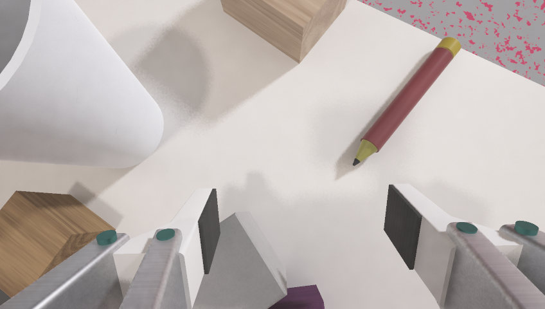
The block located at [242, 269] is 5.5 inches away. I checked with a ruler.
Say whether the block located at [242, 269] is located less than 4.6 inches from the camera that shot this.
no
